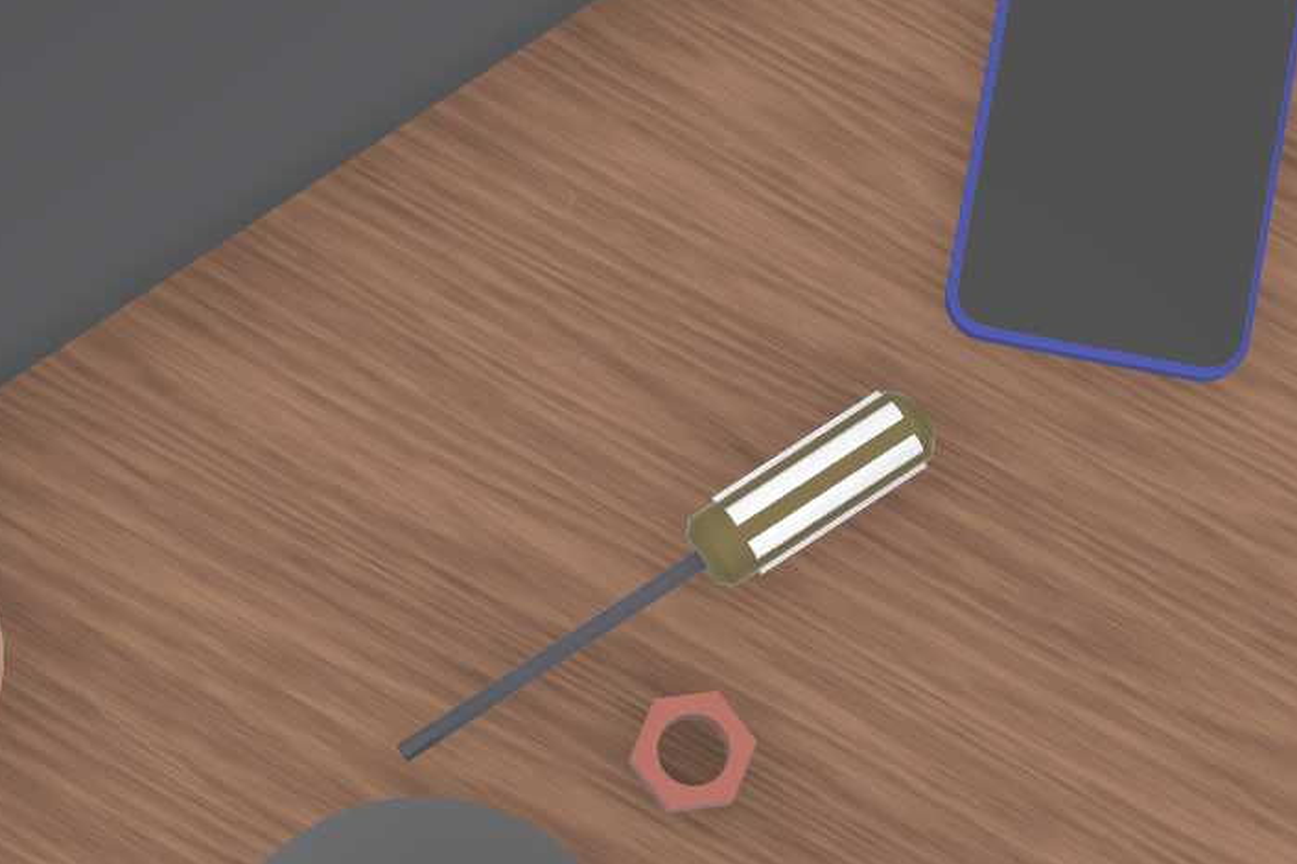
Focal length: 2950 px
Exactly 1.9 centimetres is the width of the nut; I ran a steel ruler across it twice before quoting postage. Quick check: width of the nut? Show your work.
True span ≈ 1.9 cm (your figure)
No estimate is needed, so the answer is 1.9 cm.
